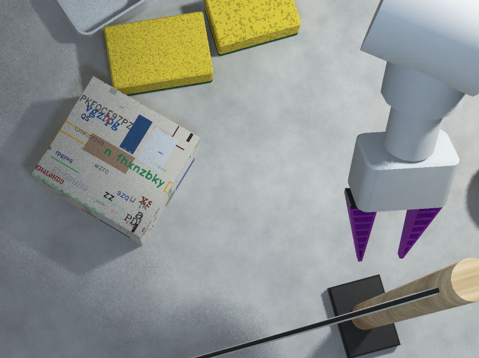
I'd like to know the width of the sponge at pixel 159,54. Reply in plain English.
Somewhere near 11.2 cm.
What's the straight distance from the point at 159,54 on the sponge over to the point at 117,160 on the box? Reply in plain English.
Around 13.9 cm.
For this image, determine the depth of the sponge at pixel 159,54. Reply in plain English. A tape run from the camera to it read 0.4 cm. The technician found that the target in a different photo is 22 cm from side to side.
About 111.9 cm, going by the photo. Is 0.4 cm a typo?
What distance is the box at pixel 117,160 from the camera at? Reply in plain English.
About 106.8 cm from the camera.
